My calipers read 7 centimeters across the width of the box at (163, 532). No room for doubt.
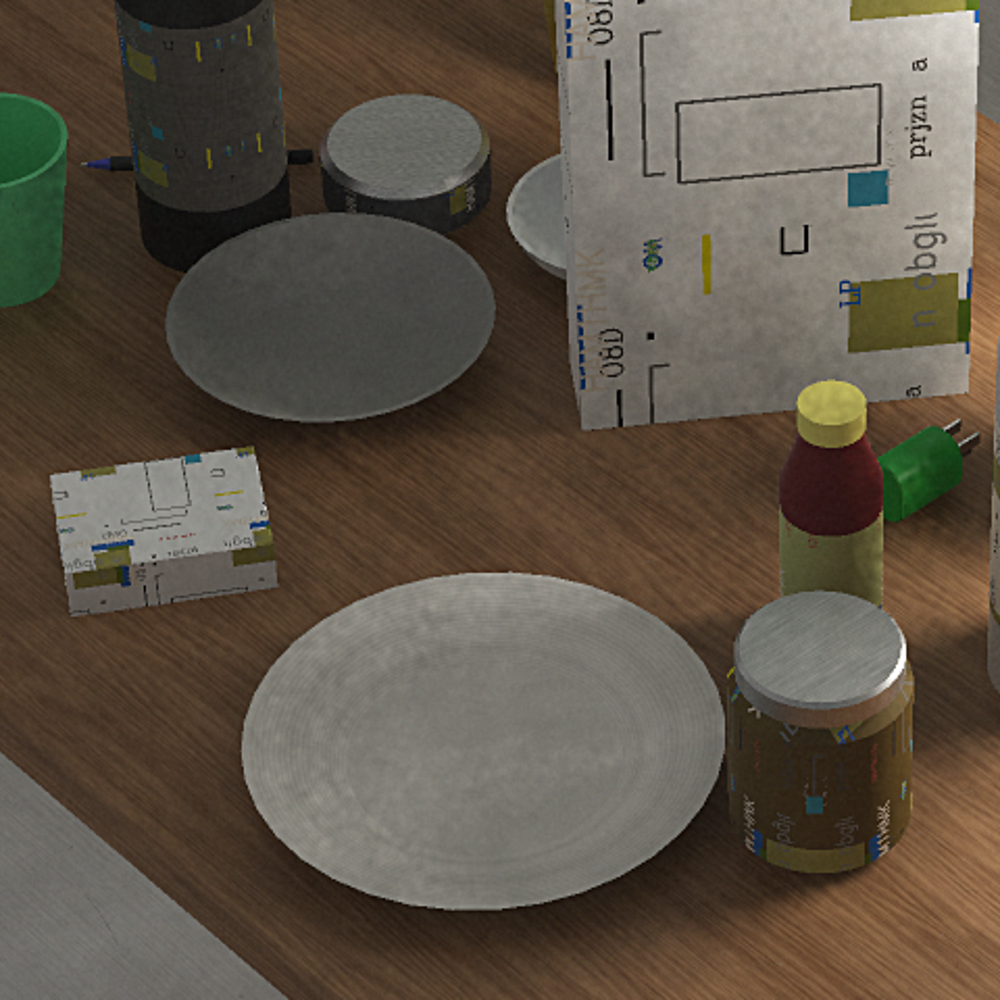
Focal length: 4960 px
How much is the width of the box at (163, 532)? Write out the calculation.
True size ≈ 7.0 cm (as stated)
No estimate is needed, so the answer is 7.0 cm.
